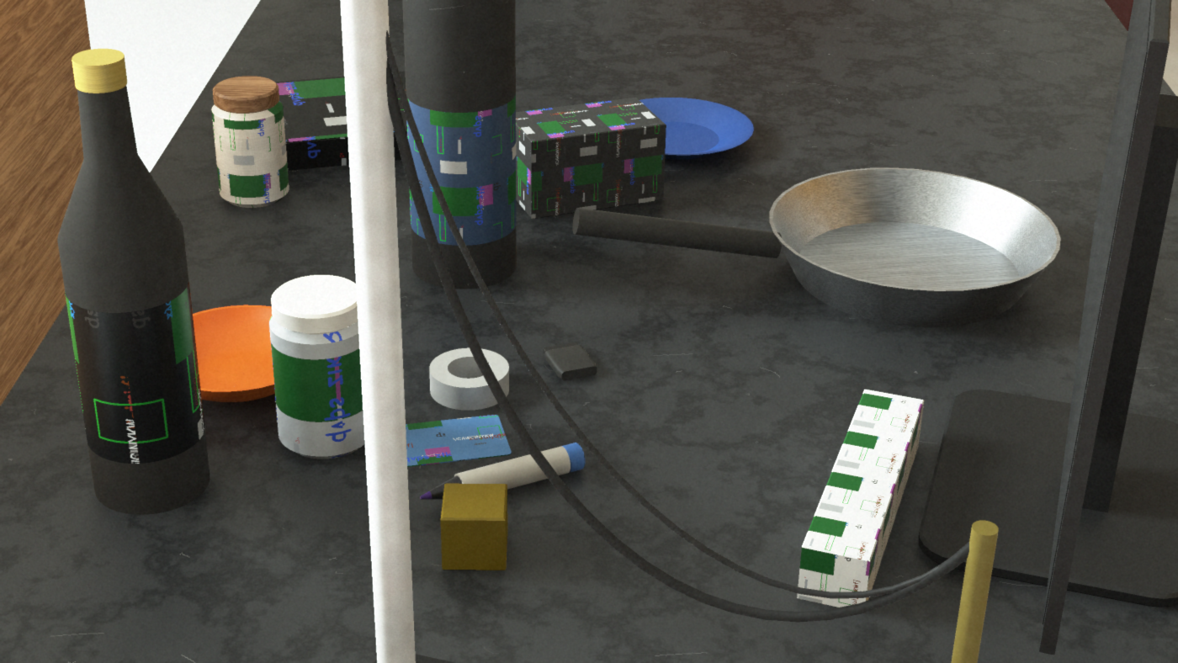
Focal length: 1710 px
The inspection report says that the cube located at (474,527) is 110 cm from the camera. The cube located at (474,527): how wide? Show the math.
Distance ≈ 110.0 cm (your figure)
Opposite edges: (441, 527), (506, 527)
Span in pixels = 506 - 441 = 65 px
Physical span = distance · span in pixels / focal length = 110.0 · 65 / 1710 = 4.2 cm
